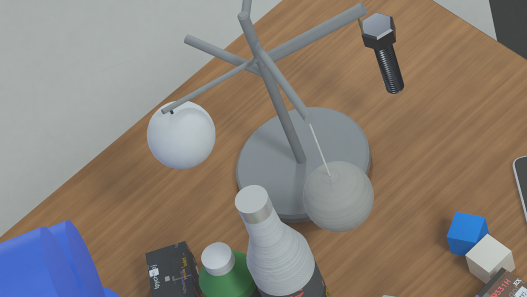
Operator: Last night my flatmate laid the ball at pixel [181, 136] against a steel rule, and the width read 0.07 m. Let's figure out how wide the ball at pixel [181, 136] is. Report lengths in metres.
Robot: 0.07
